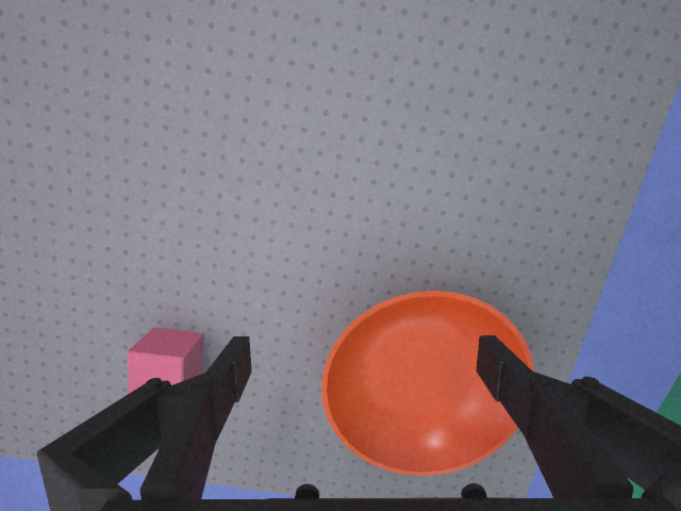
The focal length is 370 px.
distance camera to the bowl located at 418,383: 0.24 metres
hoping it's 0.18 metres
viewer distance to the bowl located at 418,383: 0.24 metres
